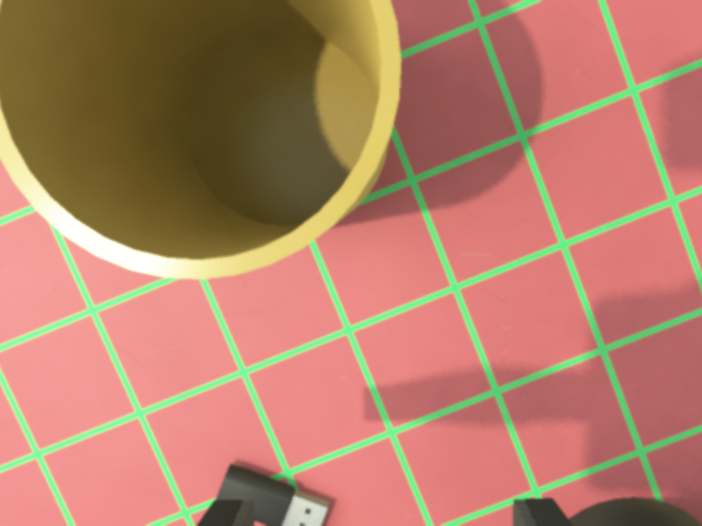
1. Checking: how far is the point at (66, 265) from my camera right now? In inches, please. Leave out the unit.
8.5
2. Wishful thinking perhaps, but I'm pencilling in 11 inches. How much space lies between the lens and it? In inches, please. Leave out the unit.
8.5
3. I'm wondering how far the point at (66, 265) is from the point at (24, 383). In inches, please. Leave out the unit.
1.6
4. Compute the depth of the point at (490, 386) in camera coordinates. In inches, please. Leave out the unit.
8.4
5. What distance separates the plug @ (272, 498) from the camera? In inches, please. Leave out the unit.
8.3
